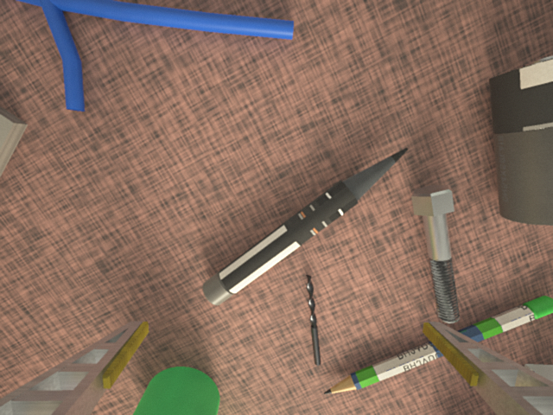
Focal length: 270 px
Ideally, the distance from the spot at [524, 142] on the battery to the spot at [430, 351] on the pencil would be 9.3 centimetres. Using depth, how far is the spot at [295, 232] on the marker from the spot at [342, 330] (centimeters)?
approx. 6.7 centimetres
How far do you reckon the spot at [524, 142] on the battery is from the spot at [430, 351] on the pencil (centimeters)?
approx. 10.8 centimetres
